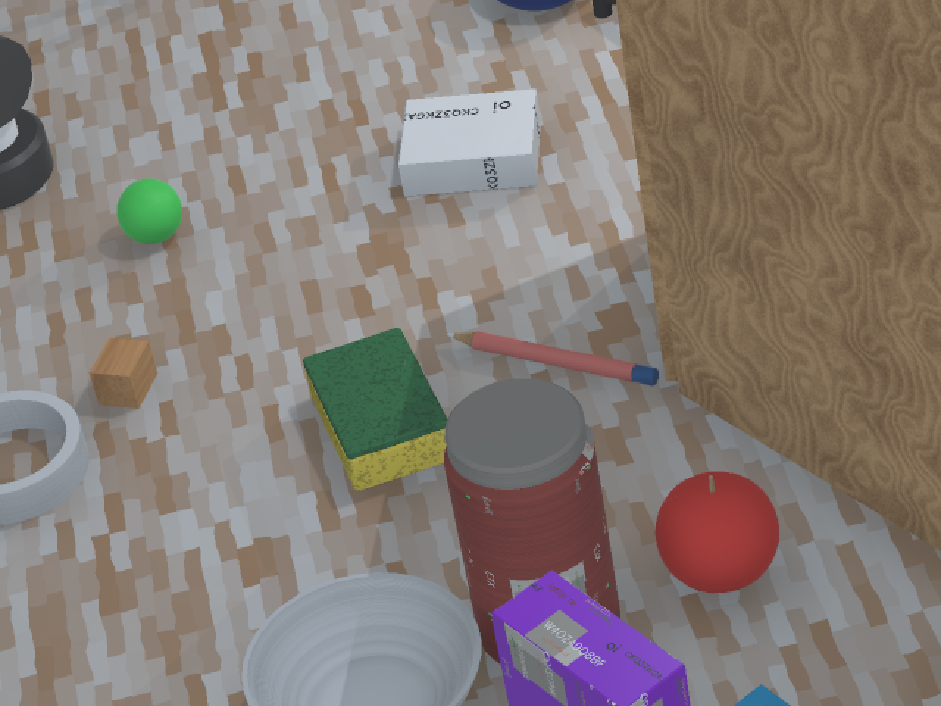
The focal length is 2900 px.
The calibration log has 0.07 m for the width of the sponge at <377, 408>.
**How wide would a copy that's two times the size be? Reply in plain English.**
That would be 0.14 m.

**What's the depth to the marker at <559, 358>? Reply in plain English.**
The camera is separated from the marker at <559, 358> by 1.86 m.

